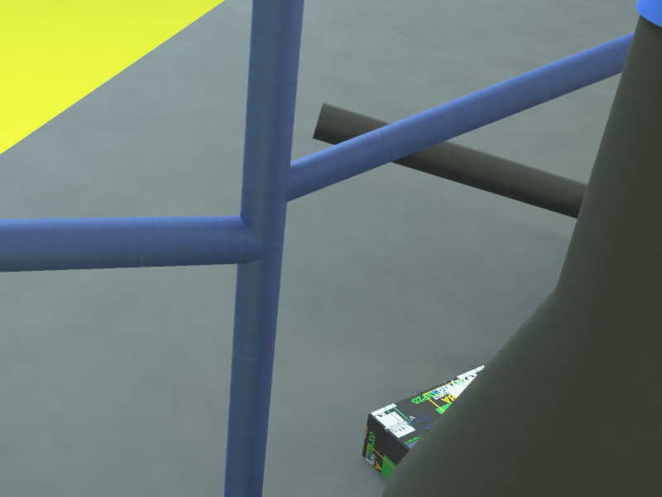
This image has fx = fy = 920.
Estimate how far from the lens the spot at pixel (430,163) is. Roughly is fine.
53 centimeters
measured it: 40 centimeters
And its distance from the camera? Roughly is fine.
40 centimeters
